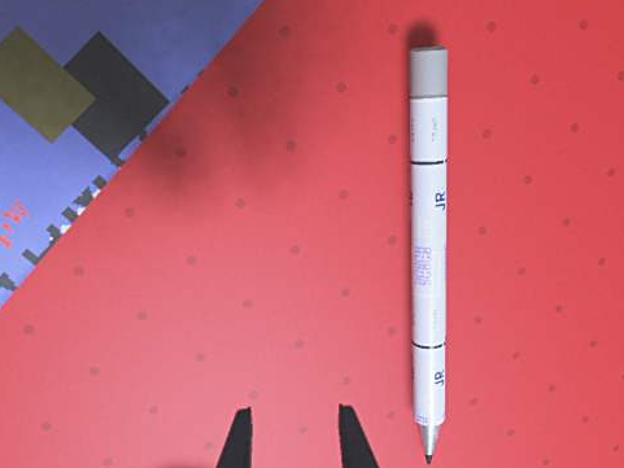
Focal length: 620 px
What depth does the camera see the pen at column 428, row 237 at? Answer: 186 mm
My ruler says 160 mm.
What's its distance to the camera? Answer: 160 mm
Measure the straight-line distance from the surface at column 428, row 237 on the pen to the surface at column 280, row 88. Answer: 53 mm
